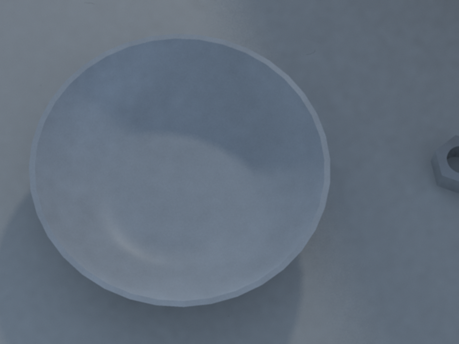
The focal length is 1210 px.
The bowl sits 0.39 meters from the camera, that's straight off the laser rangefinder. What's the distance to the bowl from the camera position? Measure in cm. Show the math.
Depth = 39.0 cm (given)
So the depth is 39.0 cm.
